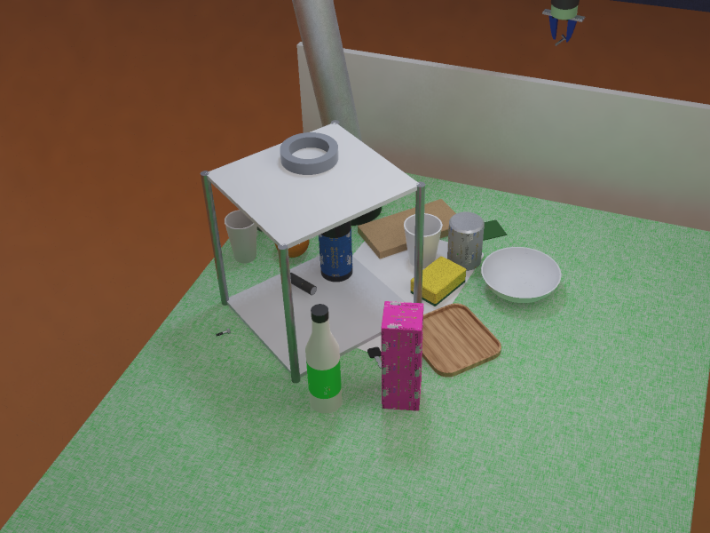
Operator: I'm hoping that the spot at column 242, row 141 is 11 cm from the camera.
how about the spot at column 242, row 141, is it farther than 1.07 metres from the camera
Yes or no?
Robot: Yes.
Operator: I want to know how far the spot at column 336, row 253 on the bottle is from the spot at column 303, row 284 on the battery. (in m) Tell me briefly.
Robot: Somewhere around 0.1 metres.
